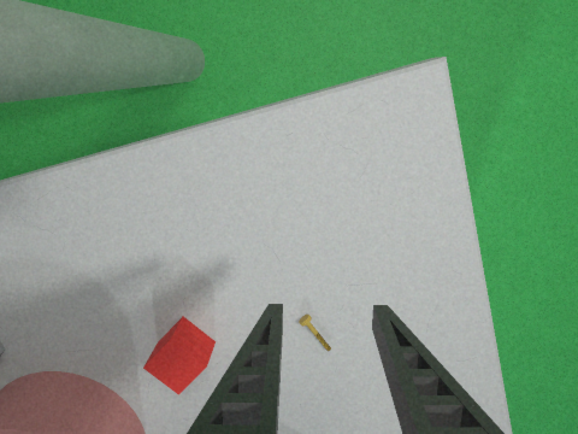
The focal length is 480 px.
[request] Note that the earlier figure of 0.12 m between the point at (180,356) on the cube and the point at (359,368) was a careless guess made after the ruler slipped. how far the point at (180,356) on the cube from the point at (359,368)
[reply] The 3D distance between the point at (180,356) on the cube and the point at (359,368) comes to 0.103 m.
